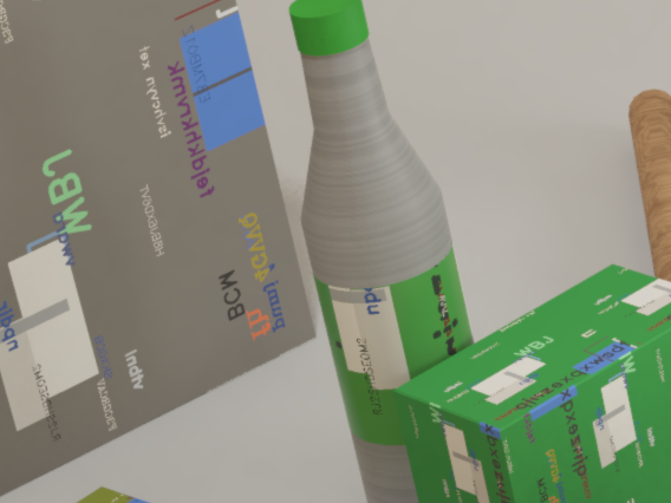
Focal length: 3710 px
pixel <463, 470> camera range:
1.5 metres
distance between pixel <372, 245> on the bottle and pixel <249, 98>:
0.2 metres
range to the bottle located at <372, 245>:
1.5 metres
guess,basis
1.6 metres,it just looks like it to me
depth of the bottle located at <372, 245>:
1.5 metres
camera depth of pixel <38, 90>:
1.6 metres
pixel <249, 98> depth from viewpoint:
1.7 metres
